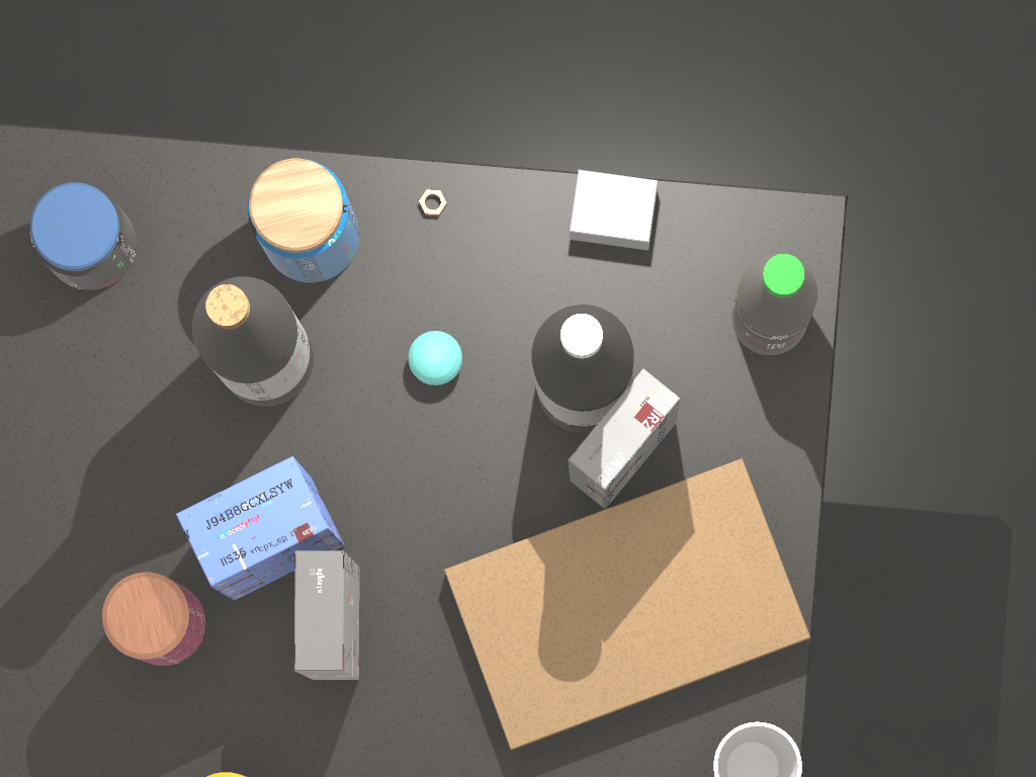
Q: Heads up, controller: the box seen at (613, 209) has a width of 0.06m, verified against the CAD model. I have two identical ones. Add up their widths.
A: 0.12m
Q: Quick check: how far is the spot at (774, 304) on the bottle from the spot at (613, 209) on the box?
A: 0.2m
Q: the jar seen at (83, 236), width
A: 0.07m
